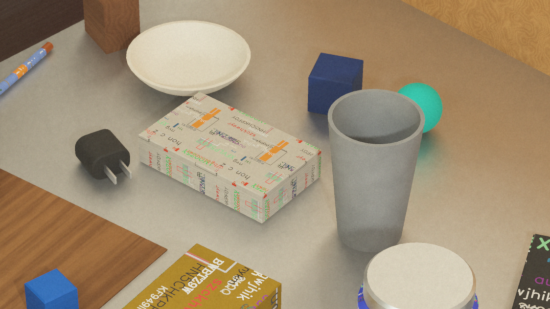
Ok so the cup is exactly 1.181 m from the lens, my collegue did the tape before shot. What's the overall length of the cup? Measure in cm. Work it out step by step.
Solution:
Distance ≈ 118.1 cm (your figure)
Edge pixels: (350, 247), (381, 89)
Apparent size = √((381 − 350)² + (247 − 89)²) = 161 px
Focal length ≈ 1740 px
Physical size = distance × apparent size / focal length = 118.1 × 161 / 1740 = 10.9 cm
